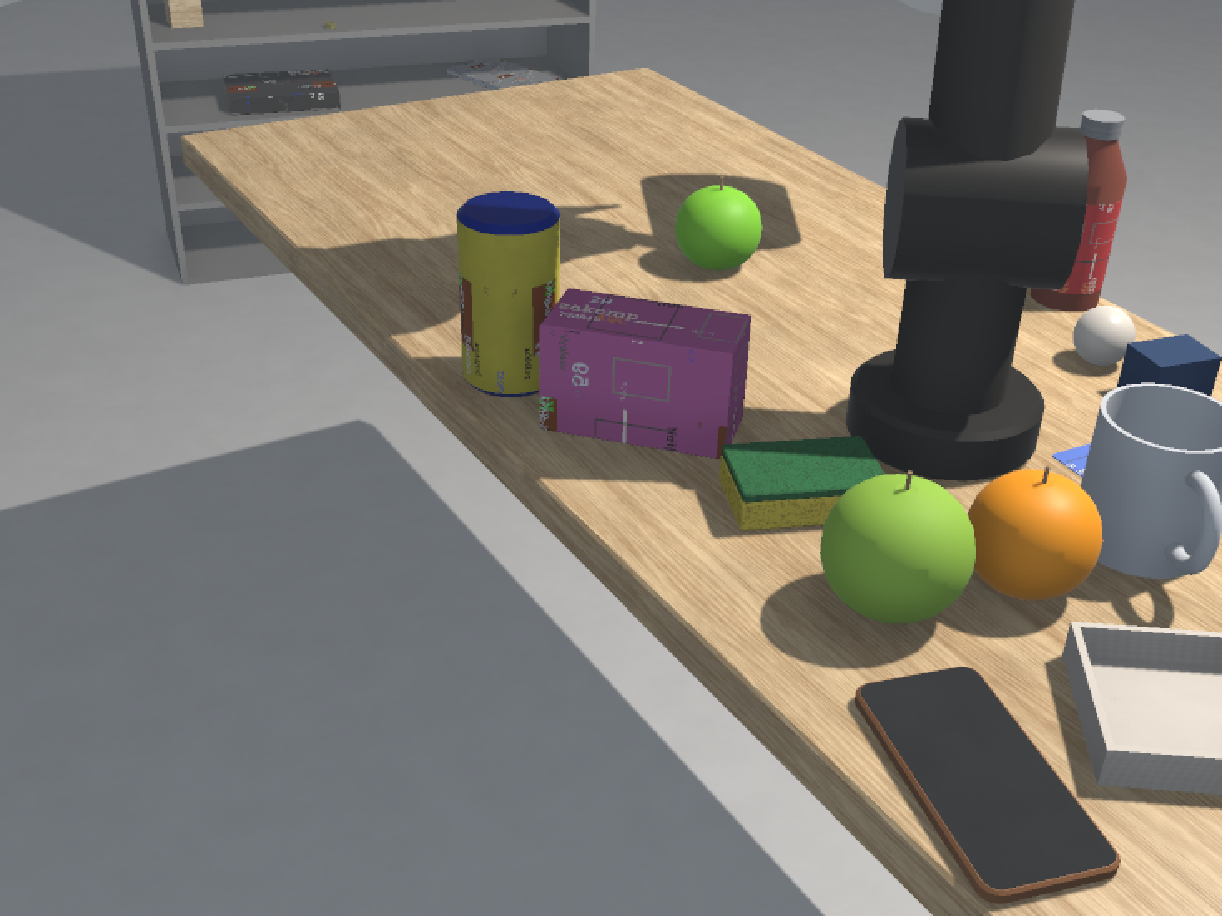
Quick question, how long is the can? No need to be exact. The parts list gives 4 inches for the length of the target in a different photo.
Approx. 5 inches.
